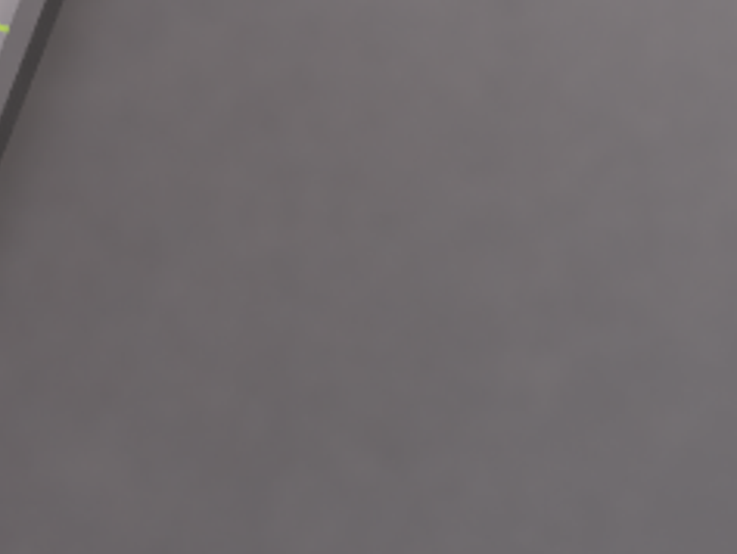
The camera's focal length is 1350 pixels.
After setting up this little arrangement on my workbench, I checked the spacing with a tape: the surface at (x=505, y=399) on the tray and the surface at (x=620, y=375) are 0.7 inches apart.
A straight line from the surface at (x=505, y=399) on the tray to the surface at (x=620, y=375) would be 0.7 inches long.
